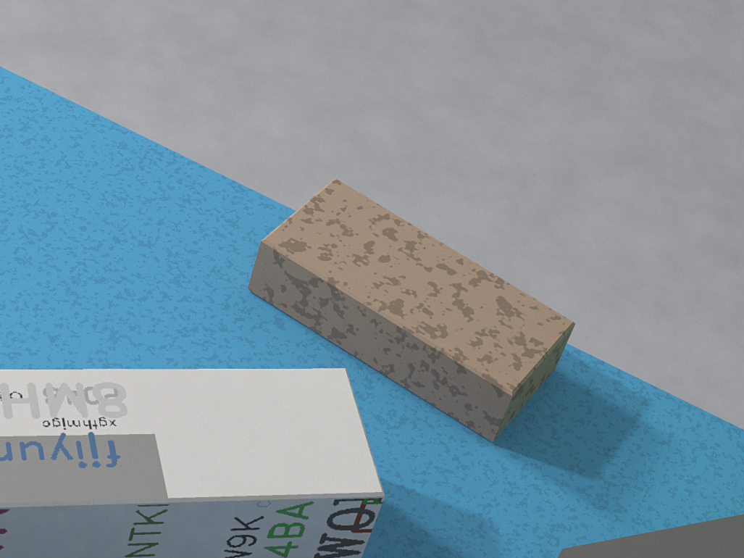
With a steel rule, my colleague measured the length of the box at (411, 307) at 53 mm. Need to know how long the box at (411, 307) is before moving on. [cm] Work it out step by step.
Actual span = 5.3 cm (from the question)
Answer: 5.3 cm
